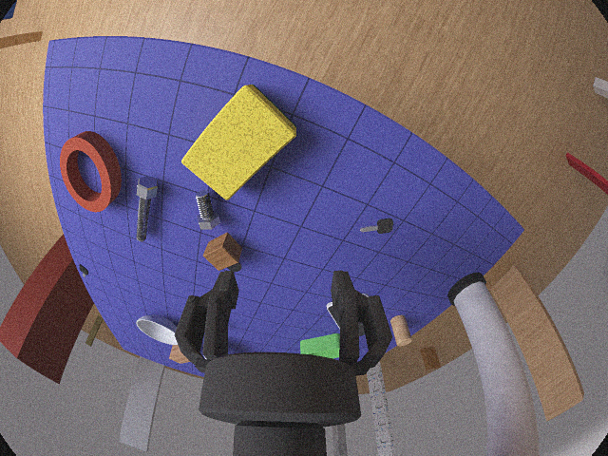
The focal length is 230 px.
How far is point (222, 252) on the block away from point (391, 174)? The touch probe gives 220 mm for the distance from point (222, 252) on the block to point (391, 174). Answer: According to the information above, 220 mm.
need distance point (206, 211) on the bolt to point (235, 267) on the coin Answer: Straight line: 111 mm.
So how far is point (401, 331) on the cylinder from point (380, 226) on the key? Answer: Straight line: 261 mm.
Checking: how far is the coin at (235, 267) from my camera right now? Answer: The depth is 322 mm.
